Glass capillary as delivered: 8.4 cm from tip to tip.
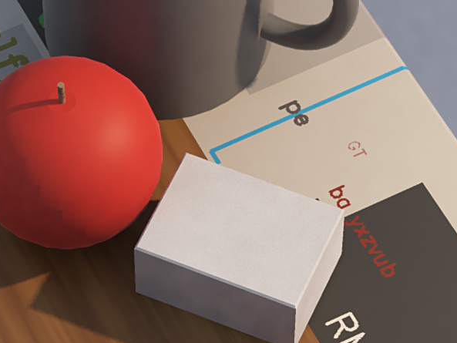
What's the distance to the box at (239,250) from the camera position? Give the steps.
Real size ≈ 7.0 cm
Opposite edges: (150, 217), (326, 283)
Size in pixels = √((326 - 150)² + (283 - 217)²) = 188 px
Focal length ≈ 2870 px
Distance = focal length × real size / size in pixels = 2870 × 7.0 / 188 = 106.9 cm
